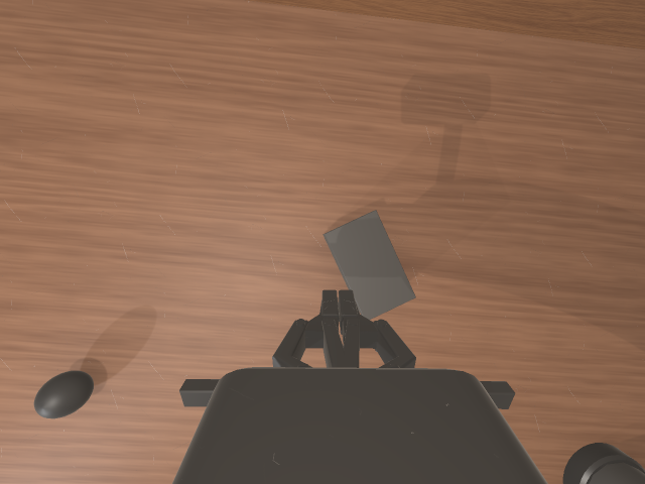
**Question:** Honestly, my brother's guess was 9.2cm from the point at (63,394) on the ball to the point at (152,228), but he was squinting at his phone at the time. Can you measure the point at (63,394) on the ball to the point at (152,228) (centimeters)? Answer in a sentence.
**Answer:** The distance from the point at (63,394) on the ball to the point at (152,228) is 18.2 centimeters.

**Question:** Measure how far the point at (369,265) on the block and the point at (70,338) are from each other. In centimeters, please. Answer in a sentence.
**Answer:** The point at (369,265) on the block and the point at (70,338) are 34.6 centimeters apart.

